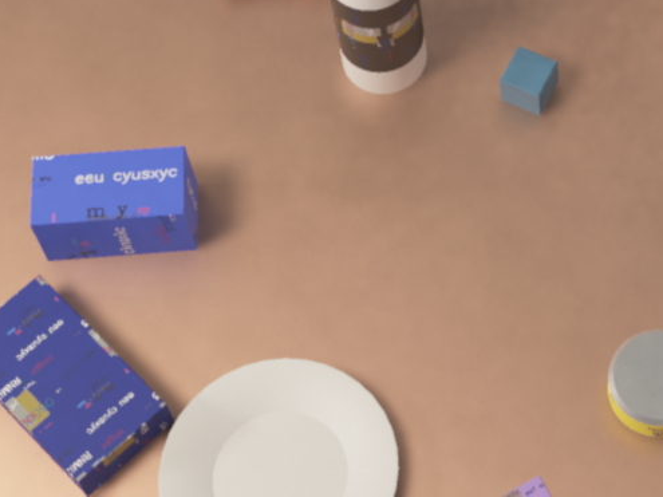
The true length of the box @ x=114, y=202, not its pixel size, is 0.14 metres.
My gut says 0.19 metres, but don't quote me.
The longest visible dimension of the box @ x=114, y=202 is 0.14 metres.
